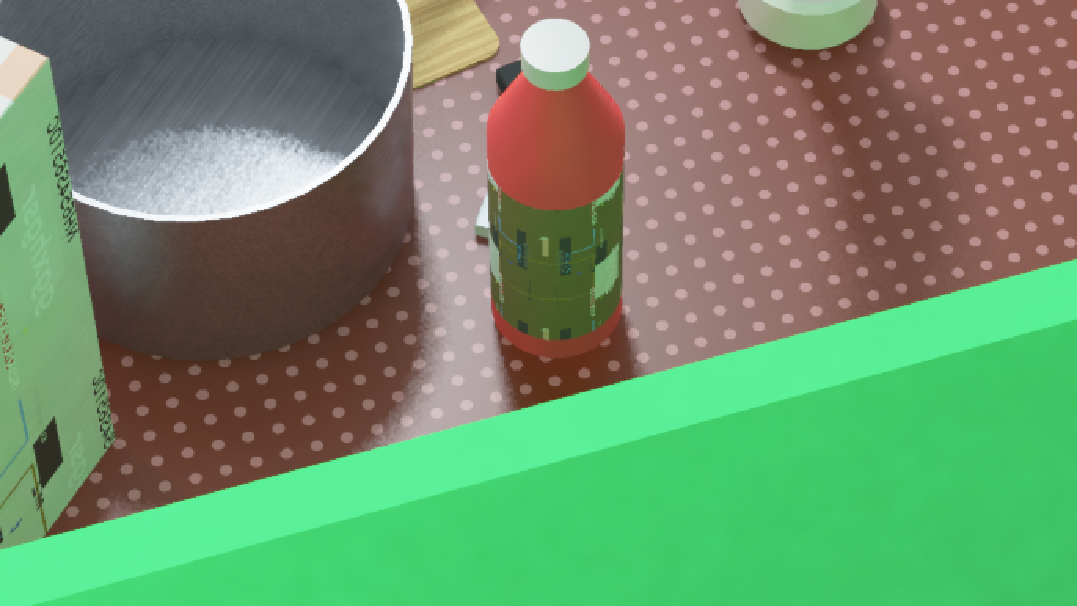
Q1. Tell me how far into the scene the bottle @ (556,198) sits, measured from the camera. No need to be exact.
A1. 1.7 m

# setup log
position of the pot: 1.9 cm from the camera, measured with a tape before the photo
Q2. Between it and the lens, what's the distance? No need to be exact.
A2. 1.9 cm can't be right. It looks like about 1.9 m.

